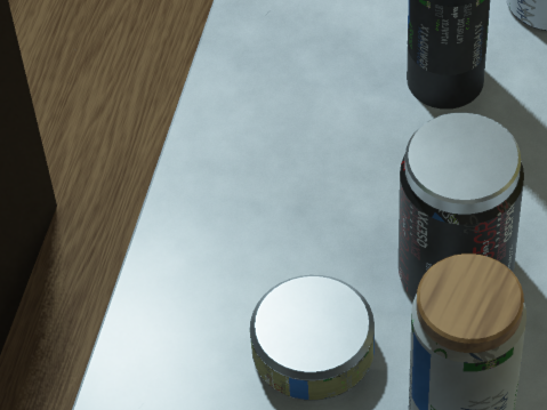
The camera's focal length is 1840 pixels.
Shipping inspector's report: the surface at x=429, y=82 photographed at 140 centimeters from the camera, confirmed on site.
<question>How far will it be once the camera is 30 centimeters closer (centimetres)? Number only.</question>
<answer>110</answer>
